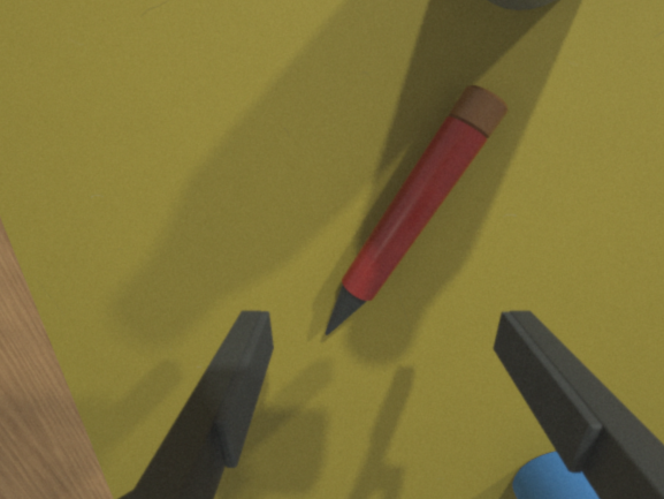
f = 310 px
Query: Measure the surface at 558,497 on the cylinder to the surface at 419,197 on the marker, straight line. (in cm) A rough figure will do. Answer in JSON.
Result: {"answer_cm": 18}
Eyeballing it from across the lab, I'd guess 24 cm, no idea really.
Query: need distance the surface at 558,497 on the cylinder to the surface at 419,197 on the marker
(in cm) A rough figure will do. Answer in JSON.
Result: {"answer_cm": 18}
